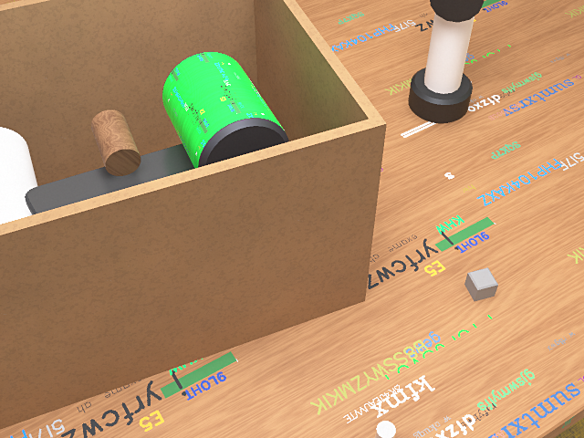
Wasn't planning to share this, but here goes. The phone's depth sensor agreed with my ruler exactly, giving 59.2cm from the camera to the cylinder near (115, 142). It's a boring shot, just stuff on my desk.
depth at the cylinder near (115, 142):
59.2cm
